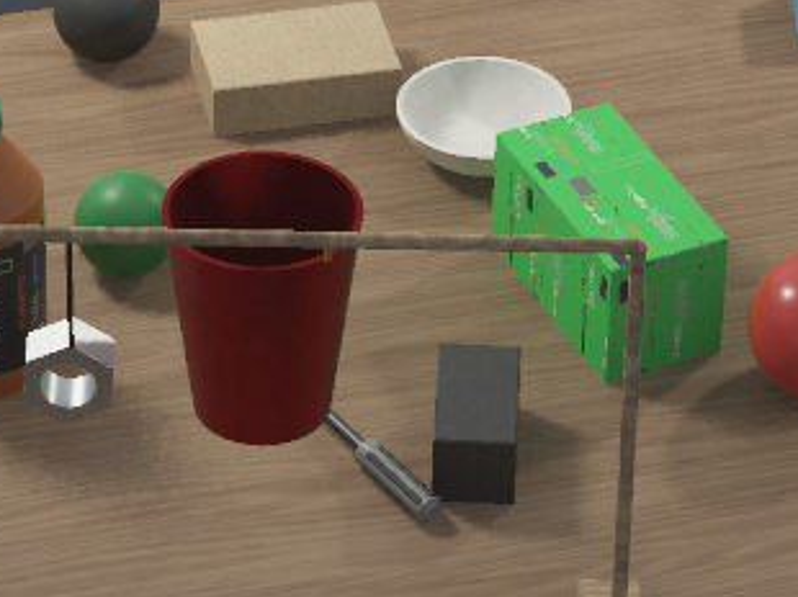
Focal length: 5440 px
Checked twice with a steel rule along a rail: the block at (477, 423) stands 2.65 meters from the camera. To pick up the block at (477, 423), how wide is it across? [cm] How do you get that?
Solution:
Distance: about 265.0 cm, as given
Opposite edges: (436, 422), (516, 425)
Span in the image = sqrt((516 - 436)^2 + (425 - 422)^2) = 80 px
Physical span = distance * span in the image / focal length = 265.0 * 80 / 5440 = 3.9 cm
